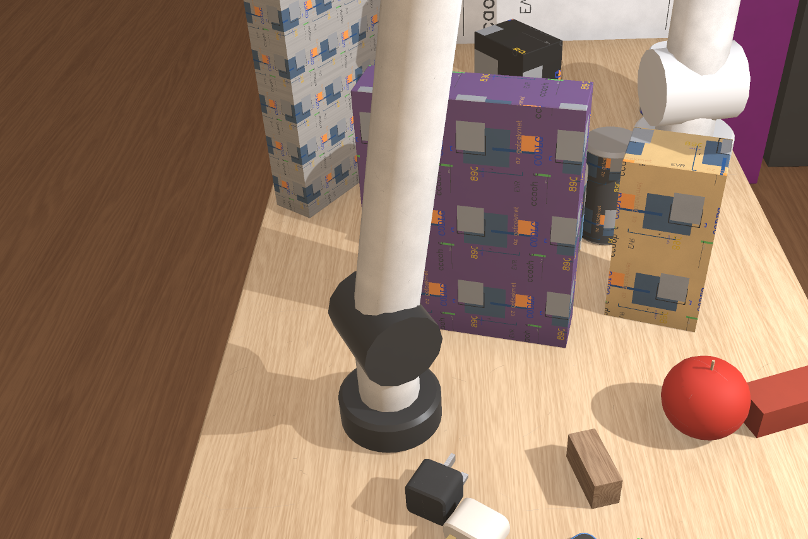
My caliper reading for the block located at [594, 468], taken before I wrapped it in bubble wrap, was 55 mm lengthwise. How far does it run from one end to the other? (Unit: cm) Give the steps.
True size = 5.5 cm (your figure)
Answer: 5.5 cm
